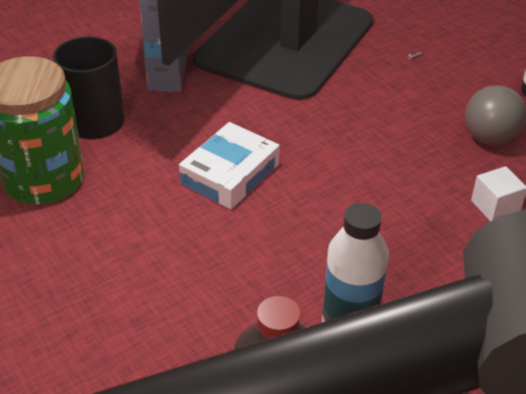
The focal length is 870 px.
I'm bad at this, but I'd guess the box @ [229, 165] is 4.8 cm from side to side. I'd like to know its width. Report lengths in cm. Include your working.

Distance ≈ 93.3 cm
Edges: (199, 192), (259, 136)
Size in pixels = √((259 − 199)² + (192 − 136)²) = 82 px
Real size = distance × size in pixels / focal length = 93.3 × 82 / 870 = 8.8 cm
